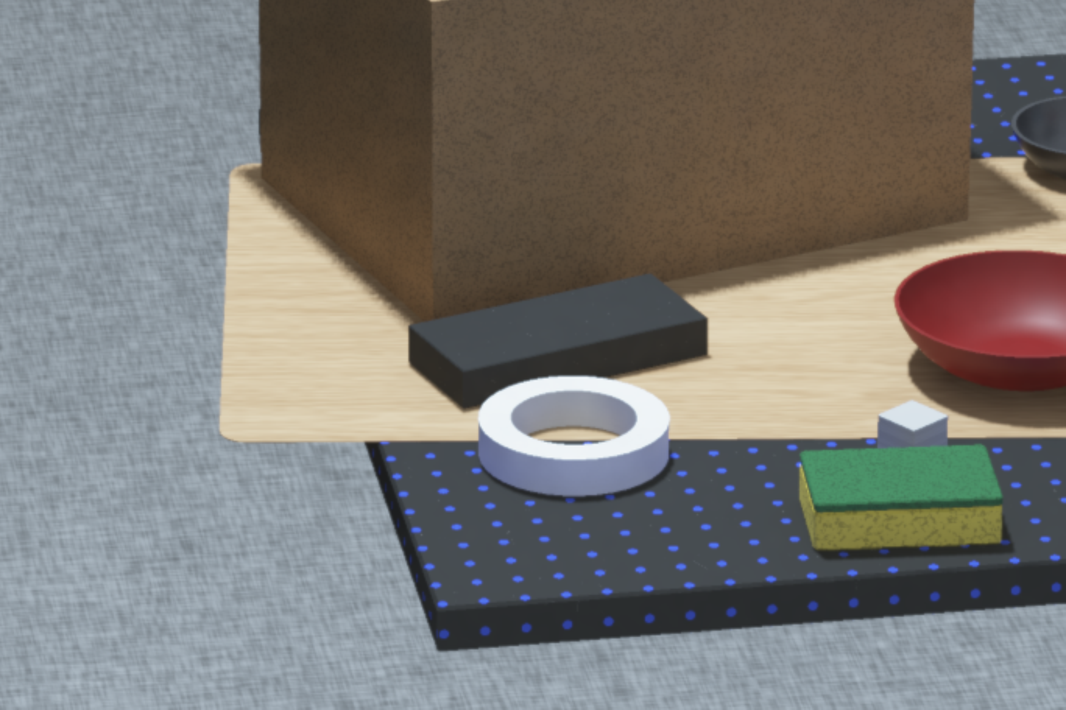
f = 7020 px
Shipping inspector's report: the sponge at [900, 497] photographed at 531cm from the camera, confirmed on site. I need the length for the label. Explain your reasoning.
Distance from the camera ≈ 531.0 cm (your figure)
Endpoints: (800, 501), (1001, 494)
Size in pixels = √((1001 − 800)² + (501 − 494)²) = 201 px
Actual size = distance from the camera × size in pixels / focal length = 531.0 × 201 / 7020 = 15.2 cm
